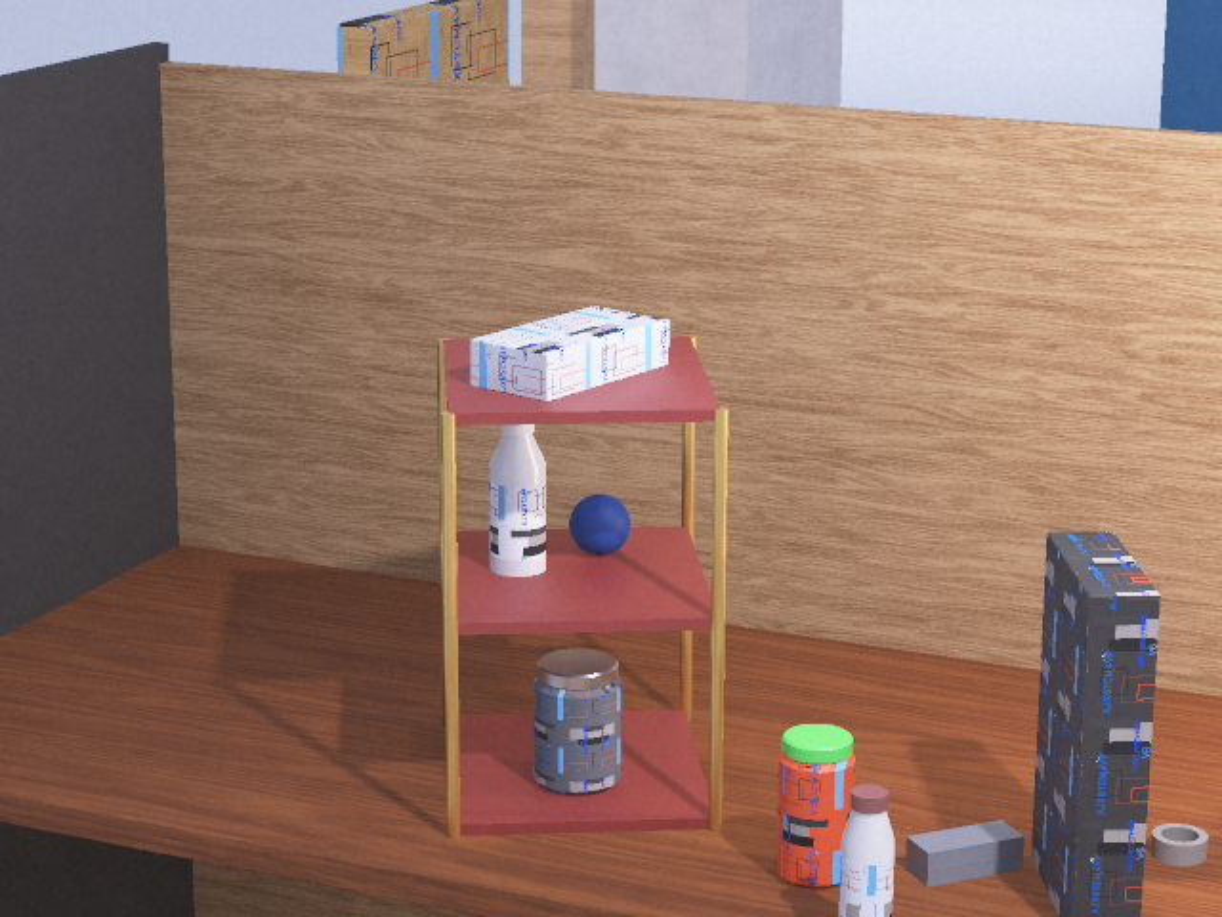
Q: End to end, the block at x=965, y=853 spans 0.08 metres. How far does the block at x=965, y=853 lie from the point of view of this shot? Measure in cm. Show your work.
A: Physical span: about 8.0 cm, as given
Opposite edges: (905, 864), (1021, 842)
Apparent span = sqrt((1021 - 905)^2 + (864 - 842)^2) = 118 px
Focal length: about 2770 px
Depth = focal length * physical span / apparent span = 2770 * 8.0 / 118 = 187.8 cm
